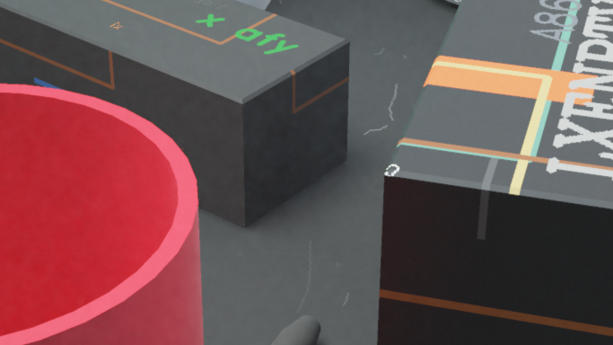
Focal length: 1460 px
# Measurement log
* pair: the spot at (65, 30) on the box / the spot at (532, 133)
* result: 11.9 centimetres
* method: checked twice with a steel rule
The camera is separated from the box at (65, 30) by 27.7 centimetres.
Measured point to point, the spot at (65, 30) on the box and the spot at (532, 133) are 11.9 centimetres apart.
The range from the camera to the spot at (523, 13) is 21.7 centimetres.
